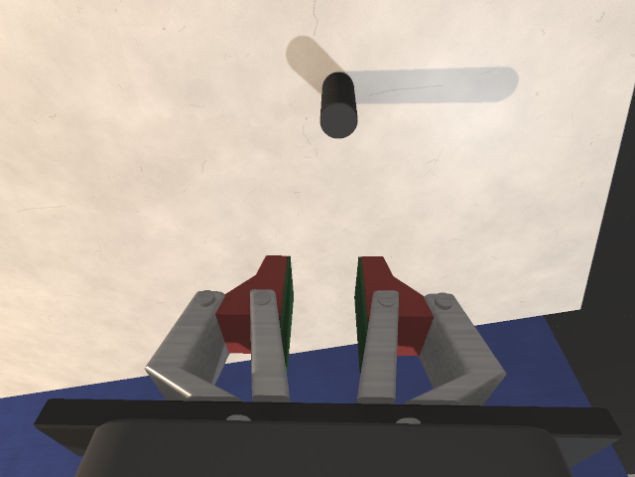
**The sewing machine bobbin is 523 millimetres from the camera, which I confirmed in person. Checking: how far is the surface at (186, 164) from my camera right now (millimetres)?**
Estimated at 308mm.

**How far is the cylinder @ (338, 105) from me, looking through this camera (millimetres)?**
That's 211mm.

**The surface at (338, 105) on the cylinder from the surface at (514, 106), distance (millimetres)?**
My estimate is 147mm.

